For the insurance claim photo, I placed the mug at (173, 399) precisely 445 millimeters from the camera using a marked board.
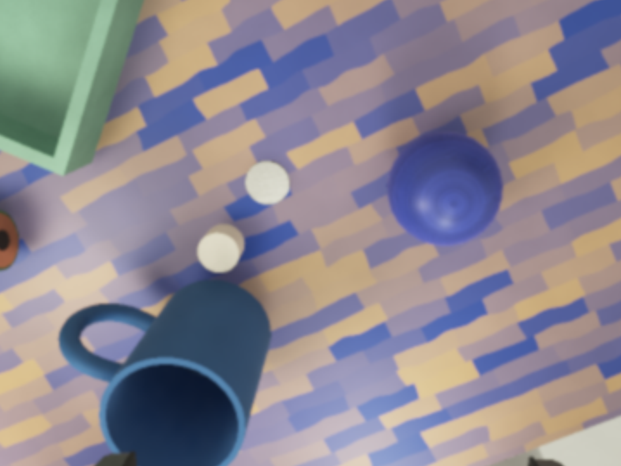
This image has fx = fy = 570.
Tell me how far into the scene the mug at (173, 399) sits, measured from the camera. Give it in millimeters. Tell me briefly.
The depth is 445 millimeters.
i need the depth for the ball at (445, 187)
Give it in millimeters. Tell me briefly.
345 millimeters.
